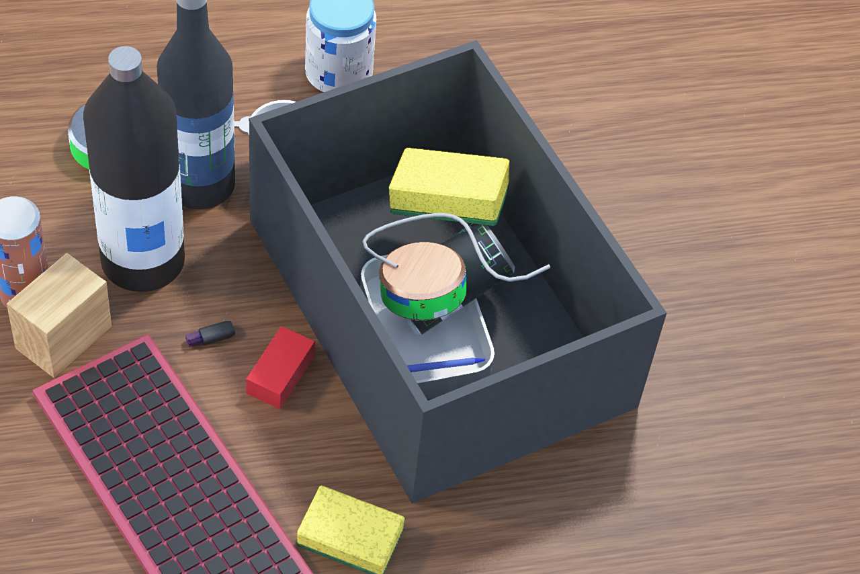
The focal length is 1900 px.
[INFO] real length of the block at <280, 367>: 0.08 m
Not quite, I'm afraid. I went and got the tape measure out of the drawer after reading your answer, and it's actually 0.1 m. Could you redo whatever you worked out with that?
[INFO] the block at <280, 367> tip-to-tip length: 0.1 m
